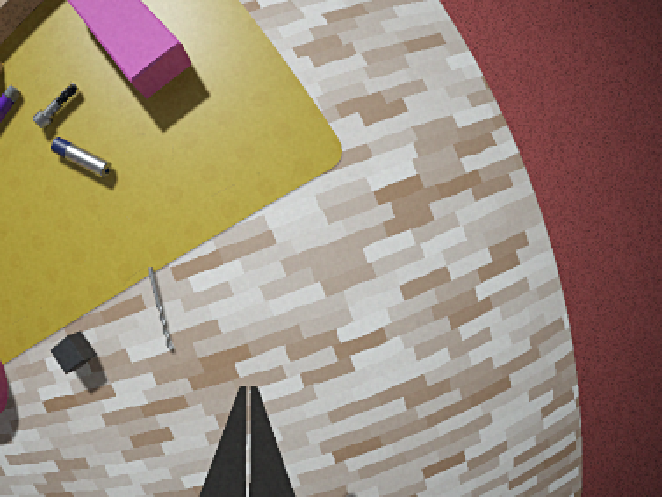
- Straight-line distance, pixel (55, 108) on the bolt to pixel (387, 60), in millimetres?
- approximately 211 millimetres
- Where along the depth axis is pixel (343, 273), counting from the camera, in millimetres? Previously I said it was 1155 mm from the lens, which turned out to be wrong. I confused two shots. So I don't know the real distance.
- approximately 212 millimetres
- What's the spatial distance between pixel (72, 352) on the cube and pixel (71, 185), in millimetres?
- approximately 103 millimetres
